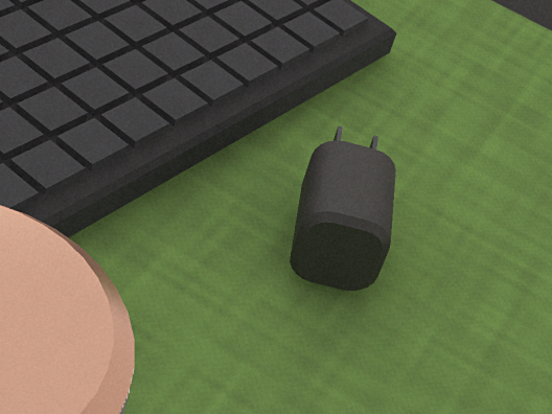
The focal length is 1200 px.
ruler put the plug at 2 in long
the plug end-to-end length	2 in
